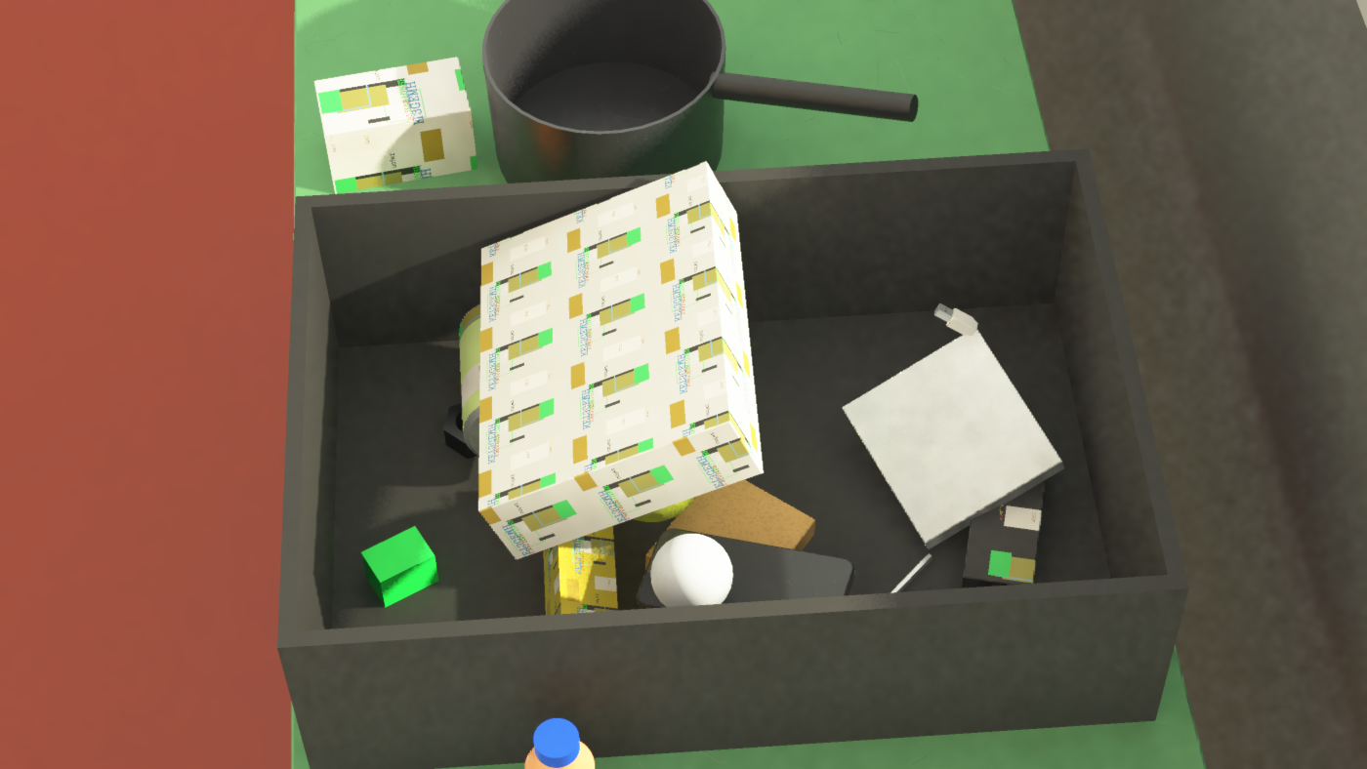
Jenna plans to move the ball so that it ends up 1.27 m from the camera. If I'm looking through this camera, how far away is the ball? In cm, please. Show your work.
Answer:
Actual size ~ 5.5 cm
Edges: (651, 570), (731, 570)
Apparent size = 731 - 651 = 80 px
Focal length ~ 2510 px
Distance = focal length * actual size / apparent size = 2510 * 5.5 / 80 = 172.6 cm
